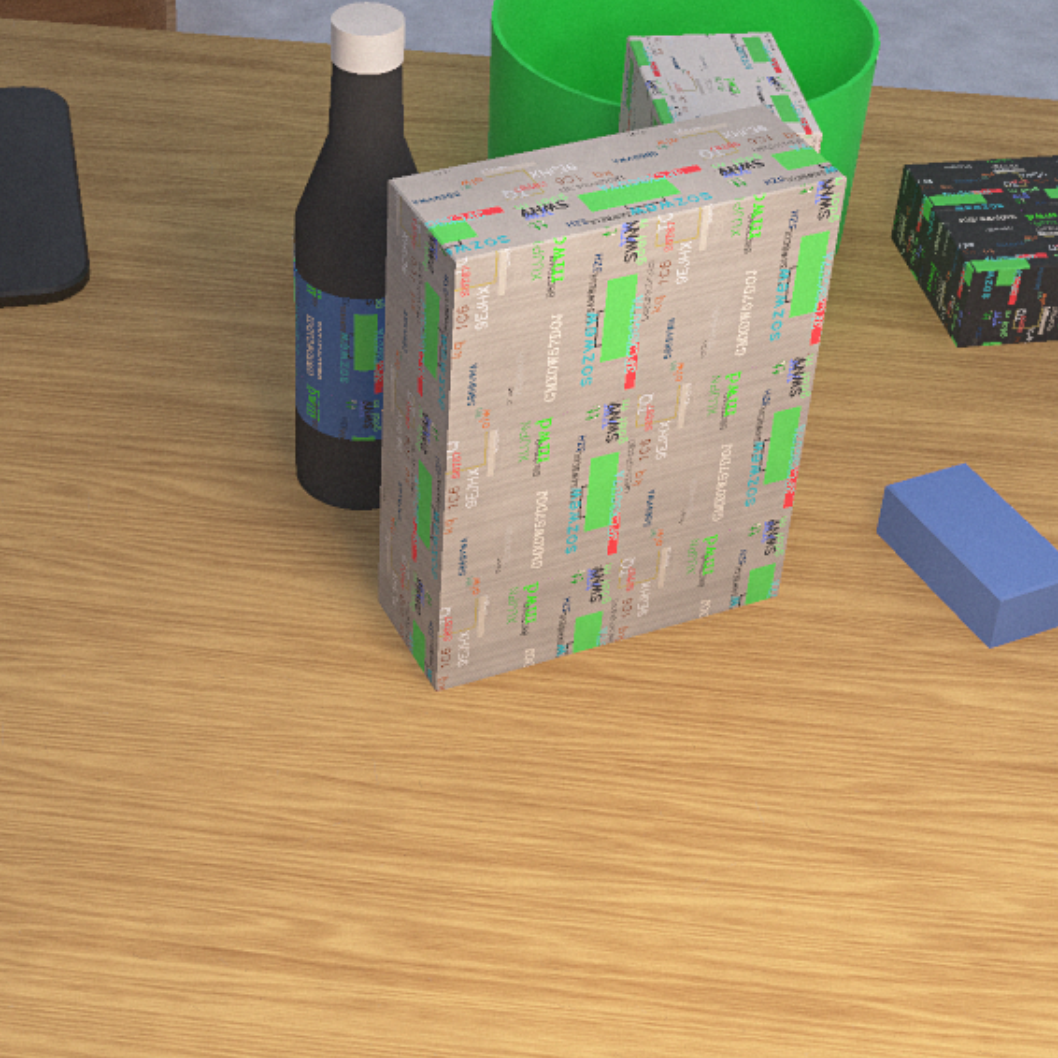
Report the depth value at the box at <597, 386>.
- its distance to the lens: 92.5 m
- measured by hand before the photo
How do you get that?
92.5 m can't be right, so I'll go by the picture.
Real size ≈ 17.5 cm
Opposite edges: (385, 392), (809, 403)
Apparent size = √((809 - 385)² + (403 - 392)²) = 424 px
Focal length ≈ 2300 px
Depth = focal length × real size / apparent size = 2300 × 17.5 / 424 = 94.9 cm
